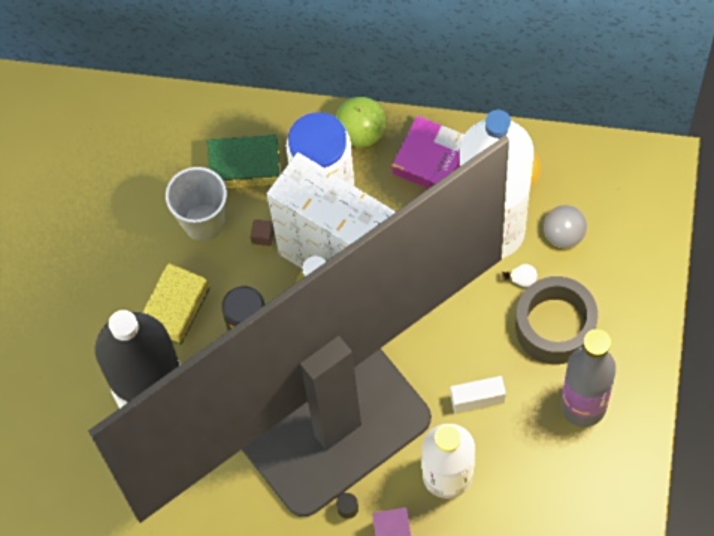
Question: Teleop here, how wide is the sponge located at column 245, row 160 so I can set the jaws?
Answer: 0.2 feet

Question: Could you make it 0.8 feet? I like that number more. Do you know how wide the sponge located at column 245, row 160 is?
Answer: 0.2 feet

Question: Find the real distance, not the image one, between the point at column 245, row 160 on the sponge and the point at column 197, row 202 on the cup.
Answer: 0.3 feet

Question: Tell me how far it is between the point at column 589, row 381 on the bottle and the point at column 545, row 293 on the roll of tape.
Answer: 0.7 feet

